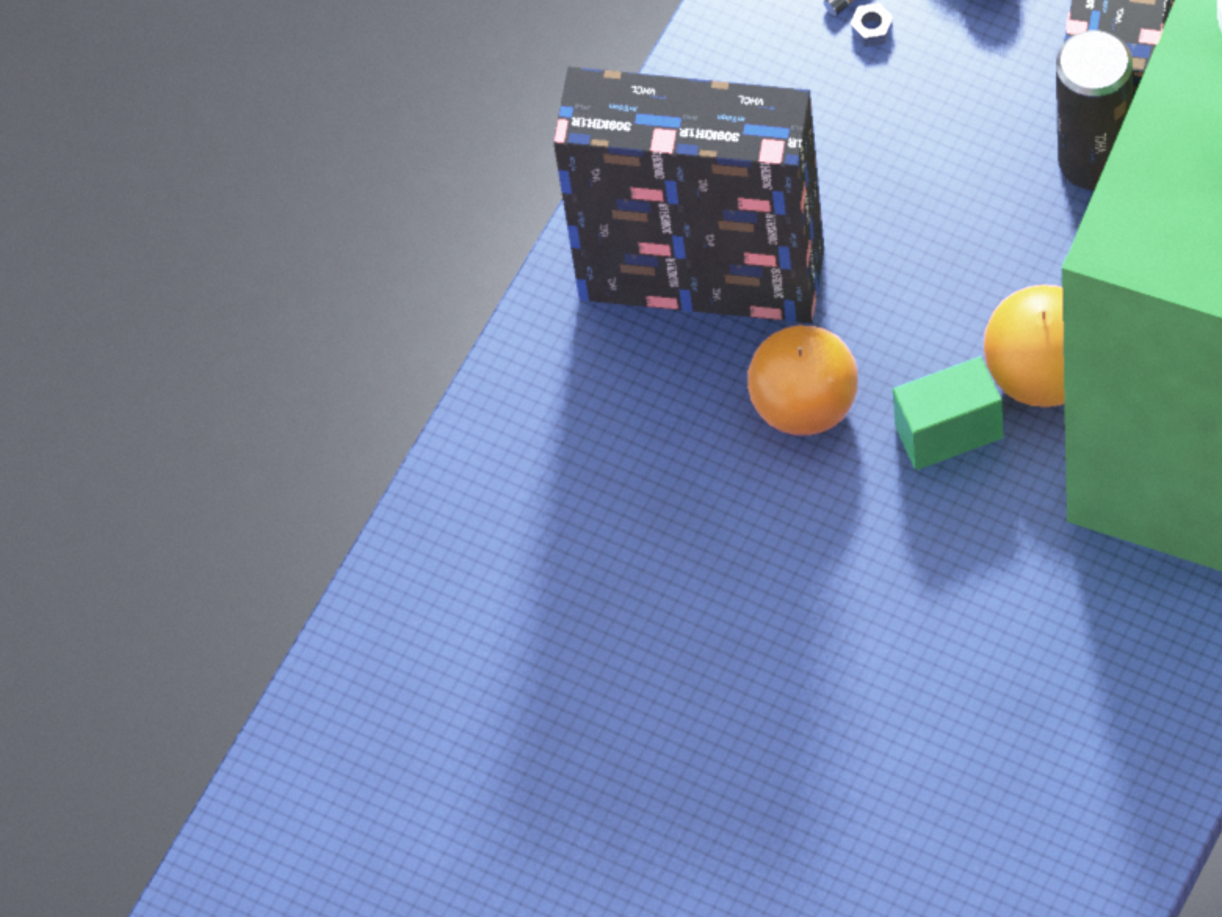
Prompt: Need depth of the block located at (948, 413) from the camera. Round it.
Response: Around 4.1 metres.

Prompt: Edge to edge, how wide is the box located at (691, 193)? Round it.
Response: Just about 0.2 metres.

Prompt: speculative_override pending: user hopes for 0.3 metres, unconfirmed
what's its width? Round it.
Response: It measures about 0.2 metres.

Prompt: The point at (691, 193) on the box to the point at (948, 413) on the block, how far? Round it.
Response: Straight line: 0.2 metres.

